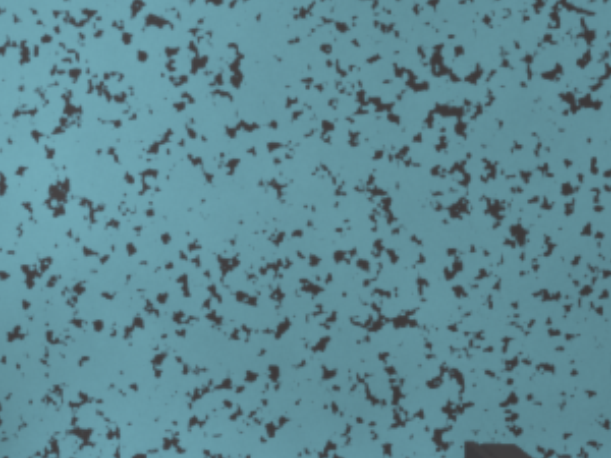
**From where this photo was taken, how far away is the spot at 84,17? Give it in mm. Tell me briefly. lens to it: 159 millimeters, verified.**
It's 159 millimeters.

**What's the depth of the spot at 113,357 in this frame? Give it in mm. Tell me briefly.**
It's 160 millimeters away.

